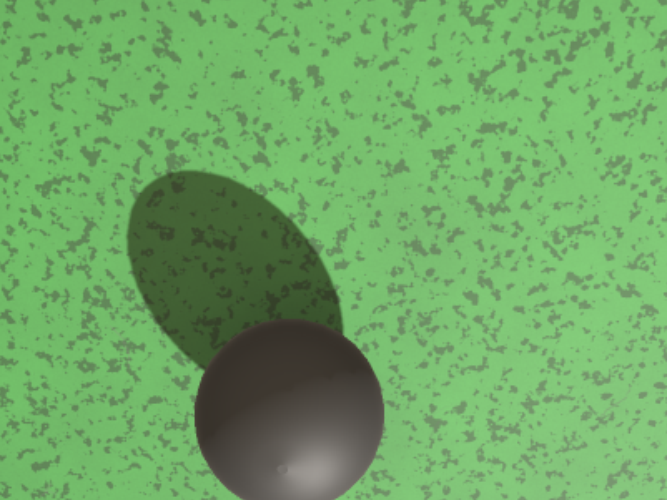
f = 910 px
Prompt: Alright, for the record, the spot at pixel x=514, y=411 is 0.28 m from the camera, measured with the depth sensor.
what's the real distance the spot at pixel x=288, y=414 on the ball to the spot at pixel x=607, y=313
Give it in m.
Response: It comes to 0.103 m.

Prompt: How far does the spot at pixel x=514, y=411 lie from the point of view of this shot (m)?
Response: Depth: 0.28 m.

